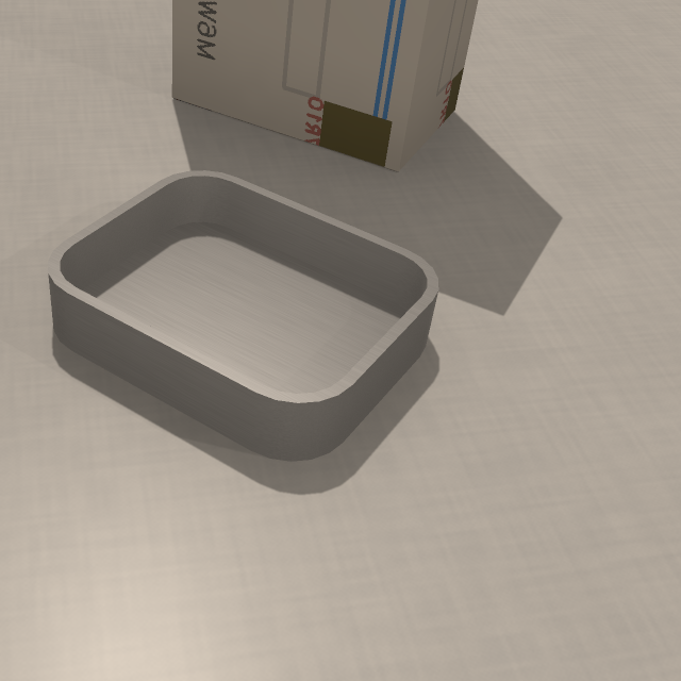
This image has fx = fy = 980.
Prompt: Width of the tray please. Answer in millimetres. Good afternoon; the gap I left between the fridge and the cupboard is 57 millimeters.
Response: Roughly 96 millimeters

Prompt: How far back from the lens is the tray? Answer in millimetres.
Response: Roughly 282 millimeters

